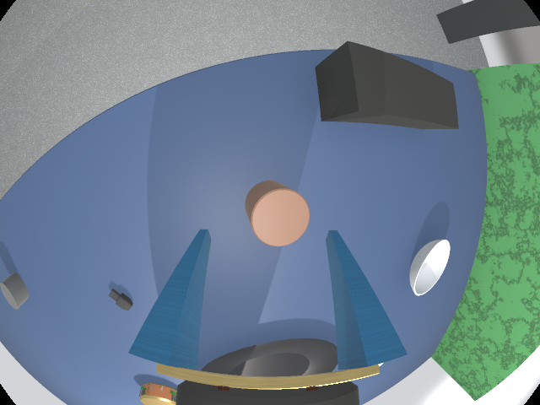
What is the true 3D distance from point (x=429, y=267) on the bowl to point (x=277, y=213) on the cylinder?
About 32.1 centimeters, straight-line.
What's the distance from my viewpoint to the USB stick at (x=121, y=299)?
Maybe 16.3 centimeters.
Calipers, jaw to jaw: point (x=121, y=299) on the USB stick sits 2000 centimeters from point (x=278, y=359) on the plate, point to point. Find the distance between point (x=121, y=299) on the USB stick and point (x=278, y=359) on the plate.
It looks closer to 23.2 centimeters, so I'd double-check that 2000 centimeters.
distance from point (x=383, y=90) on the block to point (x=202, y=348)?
The distance is about 34.2 centimeters.
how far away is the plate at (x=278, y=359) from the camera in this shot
24 centimeters or so.
